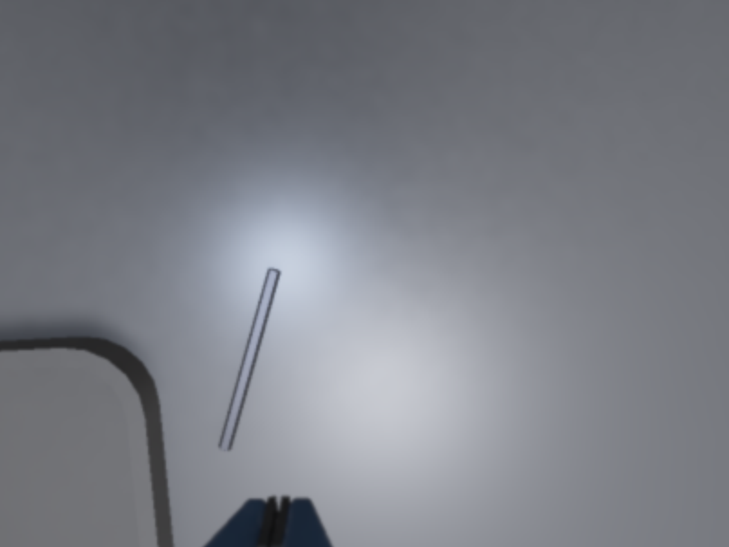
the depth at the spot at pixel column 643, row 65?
219 mm

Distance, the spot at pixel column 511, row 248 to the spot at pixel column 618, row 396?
64 mm

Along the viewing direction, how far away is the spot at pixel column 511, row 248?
226 mm

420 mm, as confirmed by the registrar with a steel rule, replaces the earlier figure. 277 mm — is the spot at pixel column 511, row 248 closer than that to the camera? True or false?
False

